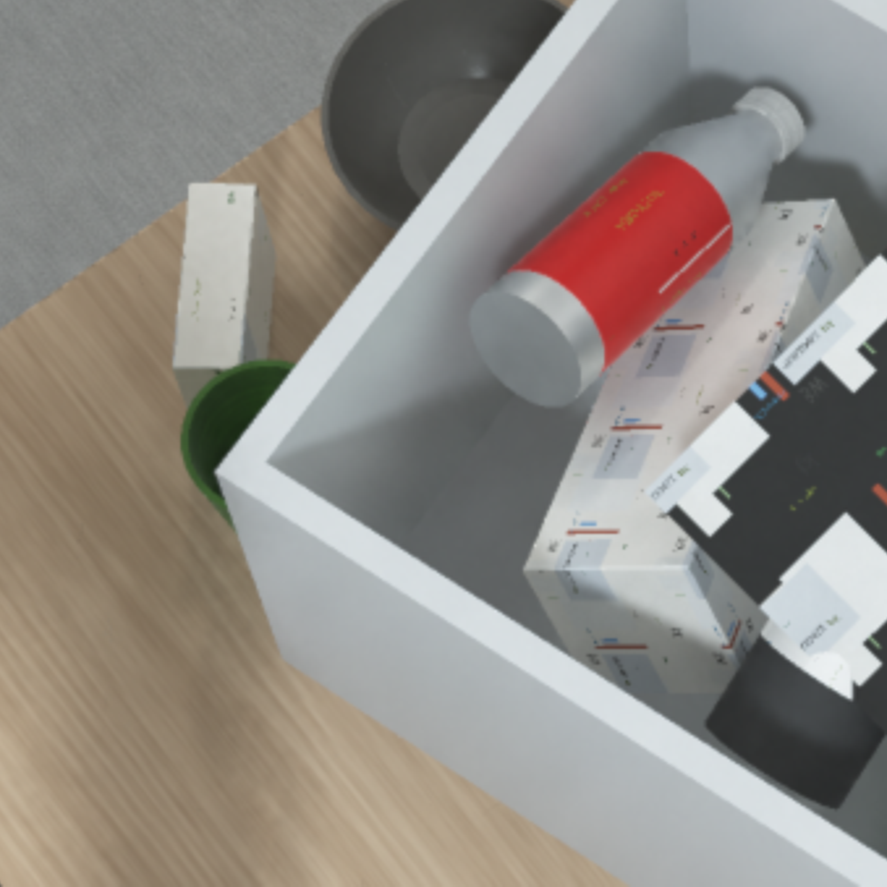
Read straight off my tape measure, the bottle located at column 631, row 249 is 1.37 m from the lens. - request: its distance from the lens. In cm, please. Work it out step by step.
Distance = 137.0 cm (your figure)
Answer: 137.0 cm
